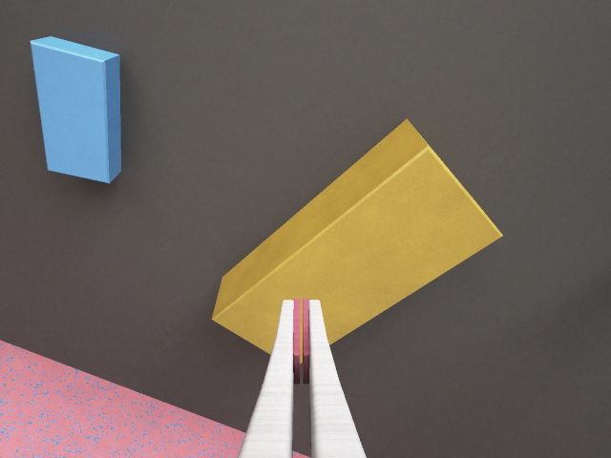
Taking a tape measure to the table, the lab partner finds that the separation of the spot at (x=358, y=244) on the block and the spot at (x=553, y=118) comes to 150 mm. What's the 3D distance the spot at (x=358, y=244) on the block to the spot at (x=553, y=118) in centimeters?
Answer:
15
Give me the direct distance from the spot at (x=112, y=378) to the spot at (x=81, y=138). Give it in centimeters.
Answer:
27.5
